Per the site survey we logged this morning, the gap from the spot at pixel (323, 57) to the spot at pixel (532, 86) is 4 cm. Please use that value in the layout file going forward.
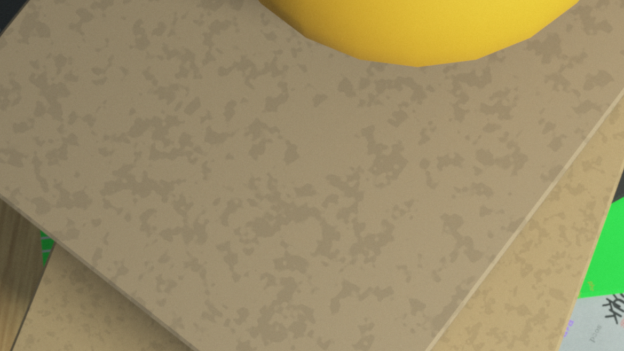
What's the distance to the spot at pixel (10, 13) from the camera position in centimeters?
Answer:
Depth: 34 cm.
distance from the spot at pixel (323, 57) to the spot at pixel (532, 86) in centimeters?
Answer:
According to the information above, 4 cm.
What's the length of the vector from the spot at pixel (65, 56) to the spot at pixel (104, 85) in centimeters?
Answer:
It comes to 1 cm.
